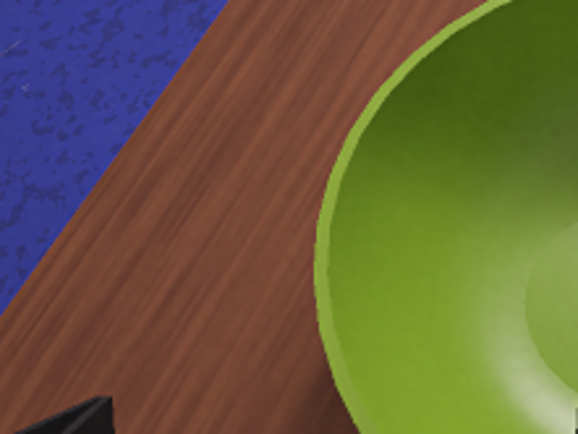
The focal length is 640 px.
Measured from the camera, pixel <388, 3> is 23.4 cm away.
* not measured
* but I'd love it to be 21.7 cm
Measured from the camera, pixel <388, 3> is 23.4 cm away.
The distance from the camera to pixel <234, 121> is 23.3 cm.
